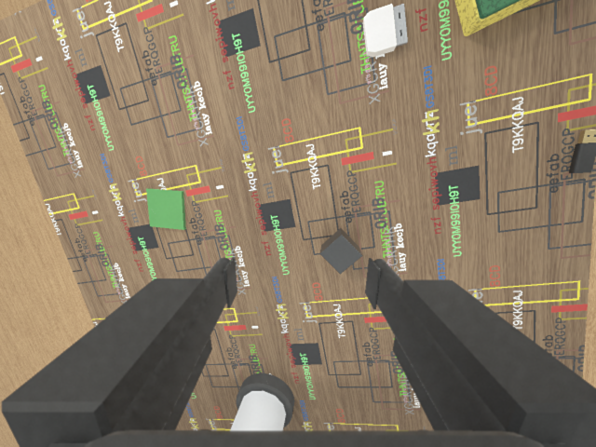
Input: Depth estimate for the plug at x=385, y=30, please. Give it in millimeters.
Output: around 207 millimetres
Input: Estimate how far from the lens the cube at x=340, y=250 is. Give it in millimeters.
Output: around 237 millimetres
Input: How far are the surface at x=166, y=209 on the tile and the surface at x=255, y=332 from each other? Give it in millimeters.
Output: around 221 millimetres
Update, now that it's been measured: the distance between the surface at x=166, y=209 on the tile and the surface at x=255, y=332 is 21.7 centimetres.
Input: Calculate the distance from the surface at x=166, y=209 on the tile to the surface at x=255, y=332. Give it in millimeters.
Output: 217 millimetres
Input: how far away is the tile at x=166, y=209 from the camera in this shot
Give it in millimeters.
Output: around 289 millimetres
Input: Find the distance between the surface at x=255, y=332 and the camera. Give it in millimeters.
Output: around 314 millimetres
